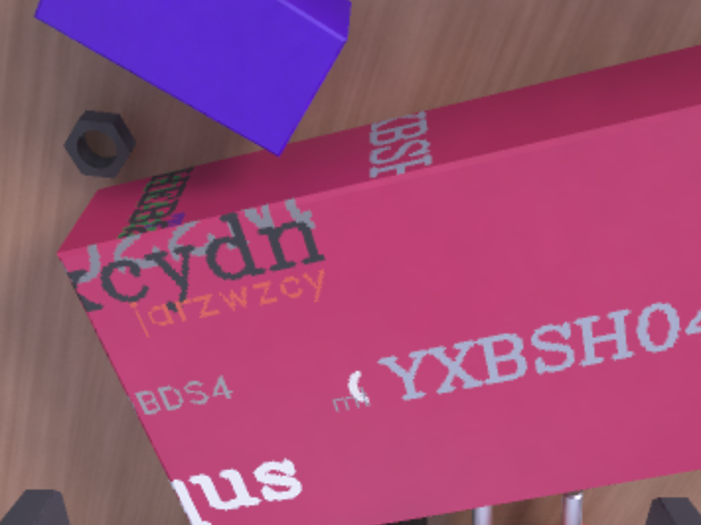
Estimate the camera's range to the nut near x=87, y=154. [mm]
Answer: 155
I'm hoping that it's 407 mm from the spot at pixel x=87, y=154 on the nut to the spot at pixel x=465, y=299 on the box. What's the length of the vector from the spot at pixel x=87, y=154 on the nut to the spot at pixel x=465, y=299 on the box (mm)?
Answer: 69
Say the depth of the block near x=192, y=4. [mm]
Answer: 122
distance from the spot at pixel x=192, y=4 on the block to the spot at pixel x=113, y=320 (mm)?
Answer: 51
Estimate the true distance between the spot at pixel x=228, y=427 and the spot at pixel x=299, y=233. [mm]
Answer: 40
